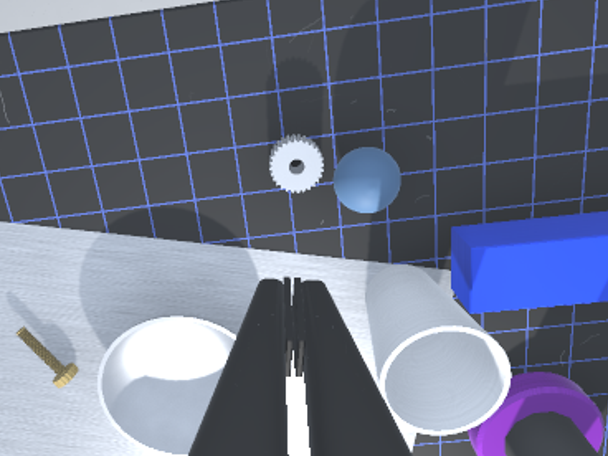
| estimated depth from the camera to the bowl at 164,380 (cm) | 39.5 |
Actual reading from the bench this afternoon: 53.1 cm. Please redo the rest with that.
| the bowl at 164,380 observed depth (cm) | 53.1 |
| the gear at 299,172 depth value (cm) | 45.2 |
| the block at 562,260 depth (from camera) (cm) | 46.4 |
